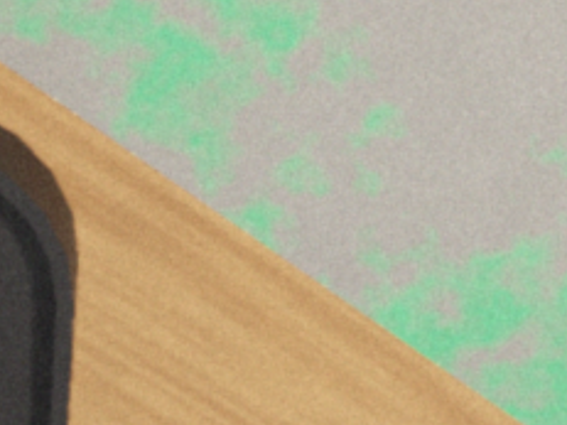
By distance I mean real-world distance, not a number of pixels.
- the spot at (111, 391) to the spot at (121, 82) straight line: 0.063 m.
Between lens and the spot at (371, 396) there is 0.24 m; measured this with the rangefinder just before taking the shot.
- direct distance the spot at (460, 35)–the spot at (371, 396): 0.072 m.
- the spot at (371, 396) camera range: 0.24 m.
